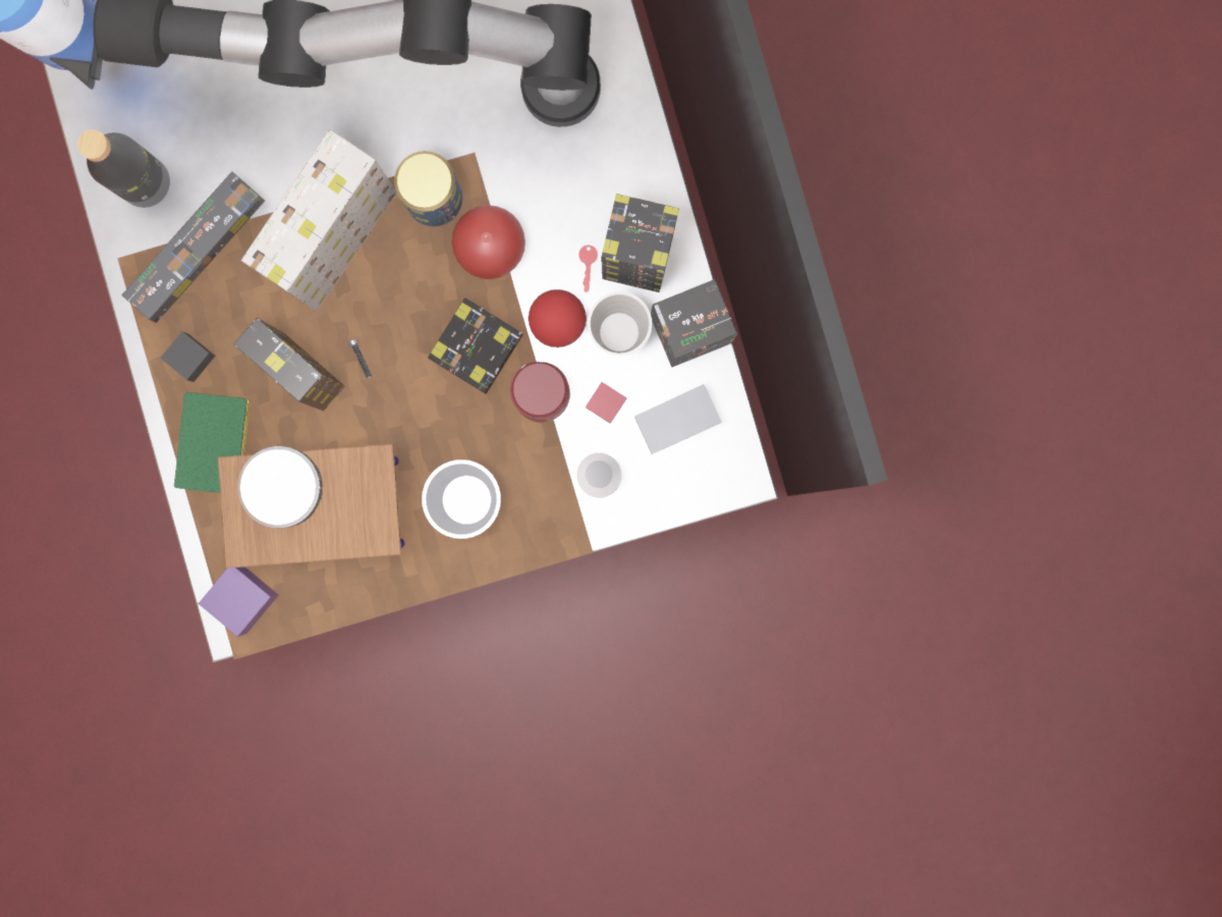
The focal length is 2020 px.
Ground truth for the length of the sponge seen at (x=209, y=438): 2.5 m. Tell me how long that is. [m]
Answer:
2.5 m can't be right. It looks like about 0.11 m.
